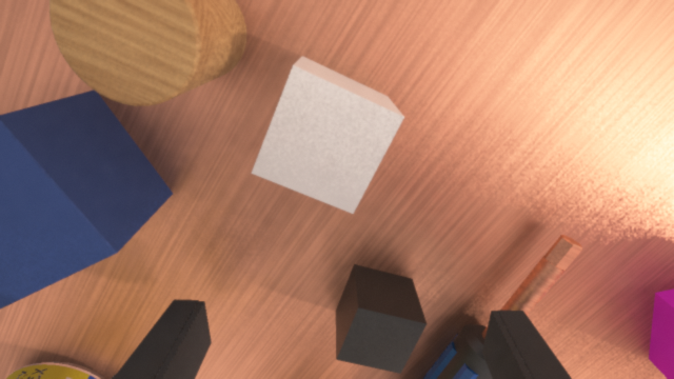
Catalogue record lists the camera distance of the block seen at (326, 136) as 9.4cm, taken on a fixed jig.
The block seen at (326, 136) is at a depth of 9.4cm.
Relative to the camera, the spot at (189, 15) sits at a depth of 7cm.
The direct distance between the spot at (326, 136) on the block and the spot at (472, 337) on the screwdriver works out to 10.5cm.
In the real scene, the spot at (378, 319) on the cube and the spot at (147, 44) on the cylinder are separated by 10.3cm, point to point.
